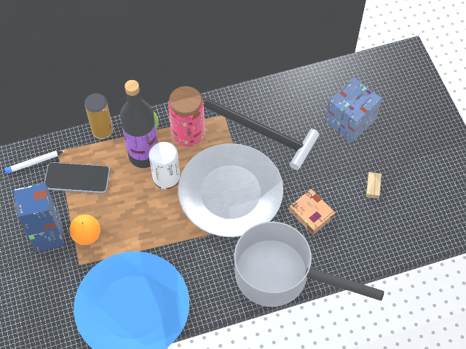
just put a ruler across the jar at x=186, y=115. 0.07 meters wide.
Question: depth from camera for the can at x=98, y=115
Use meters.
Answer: 1.82 m

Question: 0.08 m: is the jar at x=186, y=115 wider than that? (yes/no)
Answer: no

